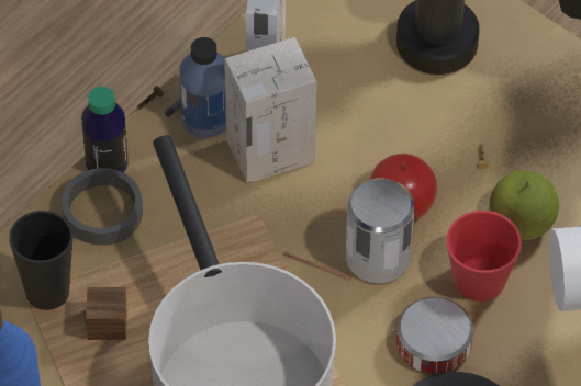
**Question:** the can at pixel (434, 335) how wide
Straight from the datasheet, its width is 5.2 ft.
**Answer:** I think there's been a mix-up: it looks like 0.3 ft, not 5.2 ft.

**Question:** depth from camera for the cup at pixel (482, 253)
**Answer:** 10.9 ft

